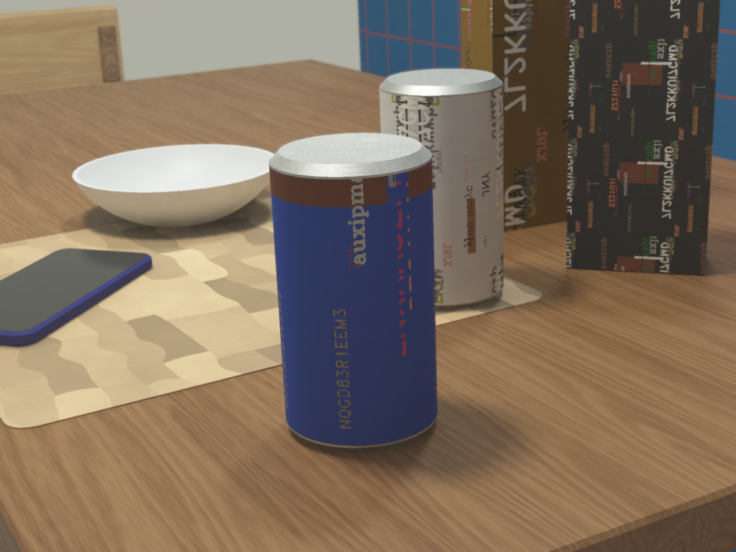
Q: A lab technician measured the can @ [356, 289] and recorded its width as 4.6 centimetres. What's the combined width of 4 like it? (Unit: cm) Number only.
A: 18.4
